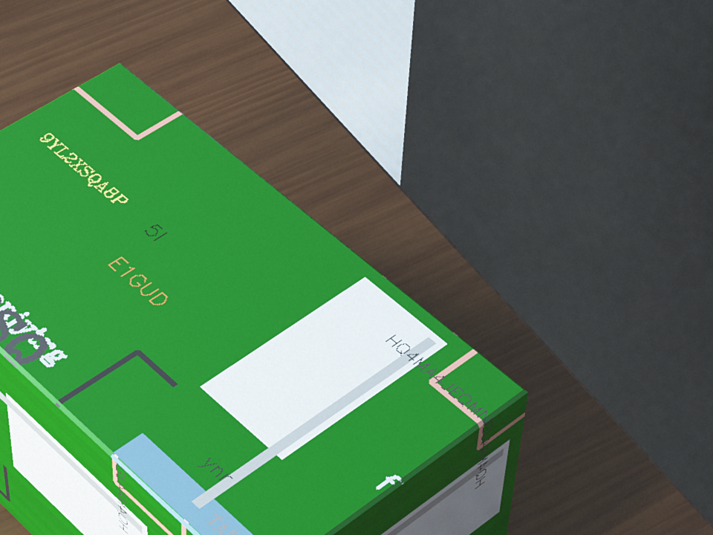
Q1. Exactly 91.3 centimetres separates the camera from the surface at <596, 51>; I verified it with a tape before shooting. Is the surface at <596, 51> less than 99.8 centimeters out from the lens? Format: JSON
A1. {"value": true}

